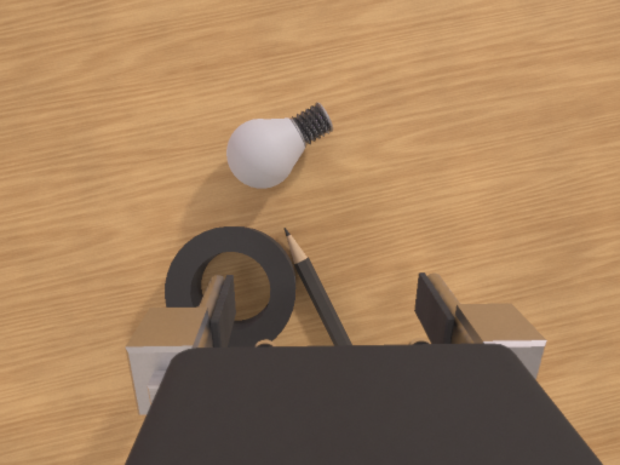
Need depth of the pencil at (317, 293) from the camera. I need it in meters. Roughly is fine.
Approx. 0.18 m

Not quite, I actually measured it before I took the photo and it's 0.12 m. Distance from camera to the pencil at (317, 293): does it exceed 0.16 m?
No

